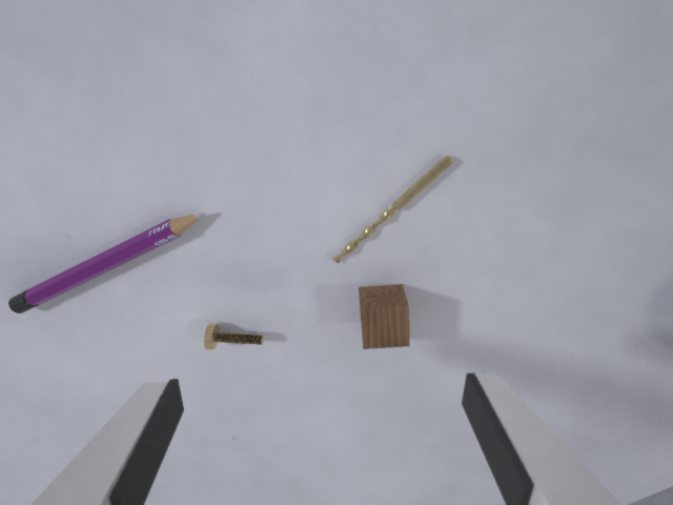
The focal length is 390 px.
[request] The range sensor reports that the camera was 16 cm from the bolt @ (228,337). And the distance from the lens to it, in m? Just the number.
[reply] 0.16
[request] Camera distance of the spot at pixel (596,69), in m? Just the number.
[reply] 0.124
